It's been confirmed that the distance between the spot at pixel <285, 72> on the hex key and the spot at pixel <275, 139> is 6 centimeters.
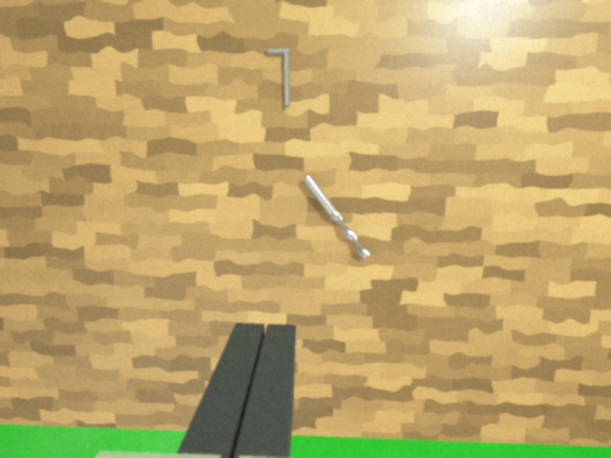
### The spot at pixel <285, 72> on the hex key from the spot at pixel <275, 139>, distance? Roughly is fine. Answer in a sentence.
The Euclidean distance from the spot at pixel <285, 72> on the hex key to the spot at pixel <275, 139> measures 6 centimeters.

